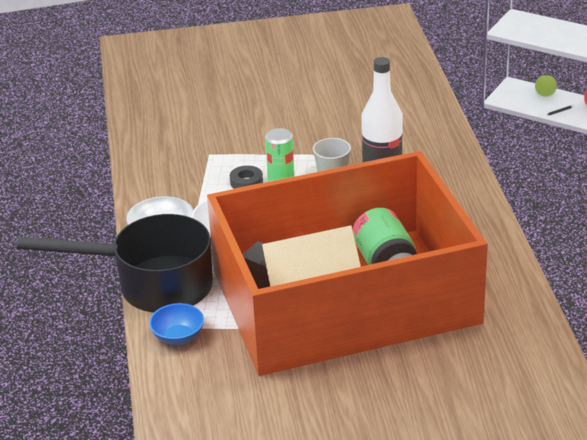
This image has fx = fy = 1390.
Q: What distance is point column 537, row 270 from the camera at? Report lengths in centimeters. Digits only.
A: 248
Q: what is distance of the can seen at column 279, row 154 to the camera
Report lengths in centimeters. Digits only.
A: 263
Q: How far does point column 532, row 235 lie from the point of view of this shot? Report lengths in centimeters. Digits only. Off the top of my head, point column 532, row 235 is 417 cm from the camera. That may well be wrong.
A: 388
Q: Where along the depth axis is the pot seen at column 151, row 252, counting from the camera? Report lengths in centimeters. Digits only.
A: 254
